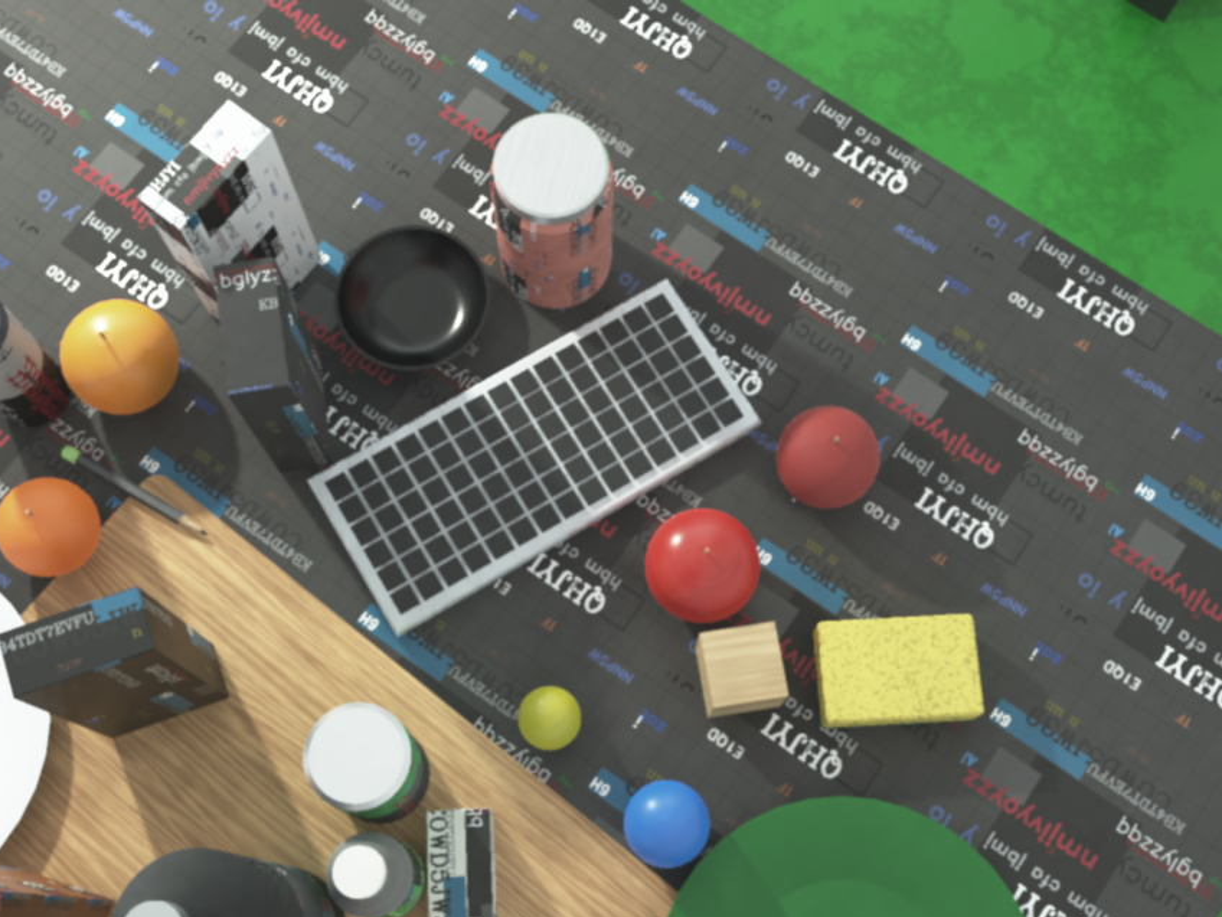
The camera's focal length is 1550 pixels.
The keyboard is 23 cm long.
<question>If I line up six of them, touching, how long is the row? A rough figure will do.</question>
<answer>It works out to 138 cm.</answer>
